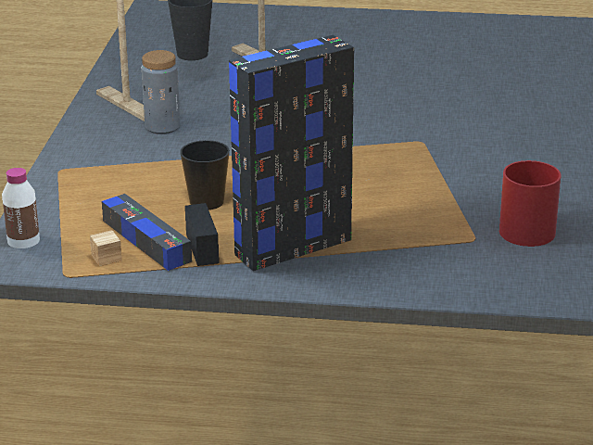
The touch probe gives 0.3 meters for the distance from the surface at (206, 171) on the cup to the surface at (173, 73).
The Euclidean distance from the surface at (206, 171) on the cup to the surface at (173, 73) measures 0.3 meters.
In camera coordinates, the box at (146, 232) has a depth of 2.2 meters.
